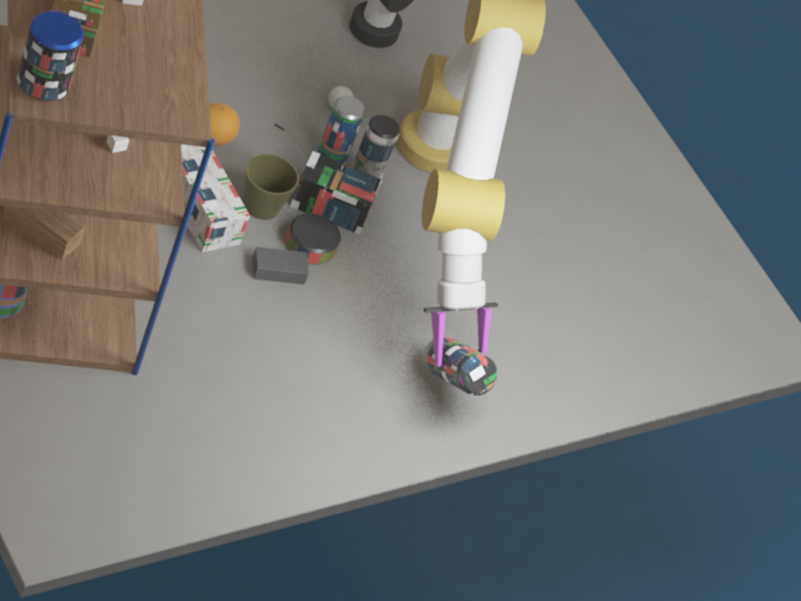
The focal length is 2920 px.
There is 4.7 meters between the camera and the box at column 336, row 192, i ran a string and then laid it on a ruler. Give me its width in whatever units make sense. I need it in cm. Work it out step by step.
Depth ≈ 470.0 cm (your figure)
Opposite edges: (300, 178), (371, 207)
Span in the image = √((371 - 300)² + (207 - 178)²) = 77 px
True span = depth · span in the image / focal length = 470.0 · 77 / 2920 = 12.4 cm
